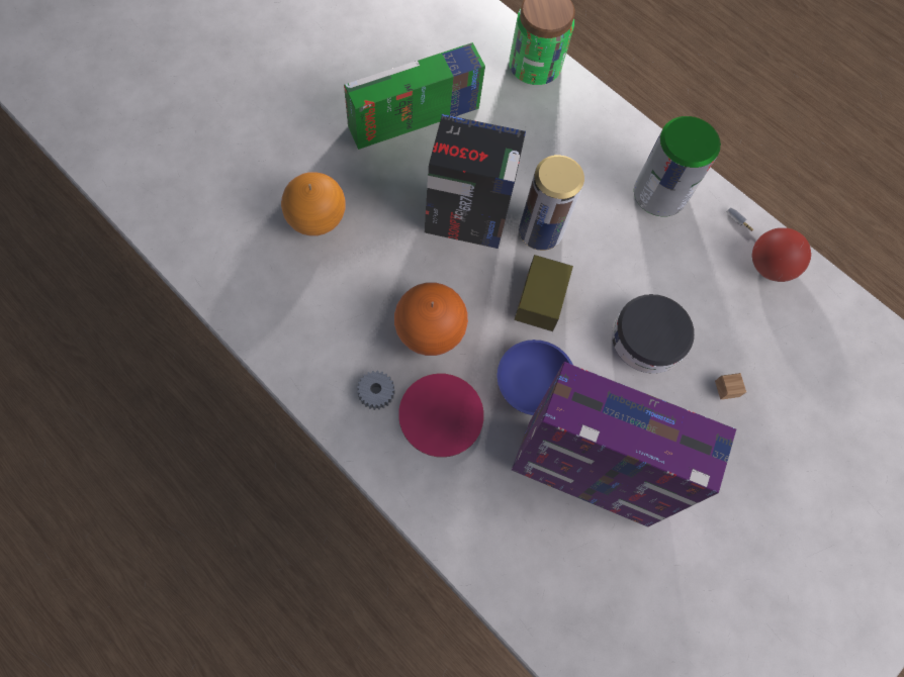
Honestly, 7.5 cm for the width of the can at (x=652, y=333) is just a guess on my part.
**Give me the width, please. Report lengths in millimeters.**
89 mm.

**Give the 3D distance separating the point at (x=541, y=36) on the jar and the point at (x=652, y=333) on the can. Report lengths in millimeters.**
377 mm.

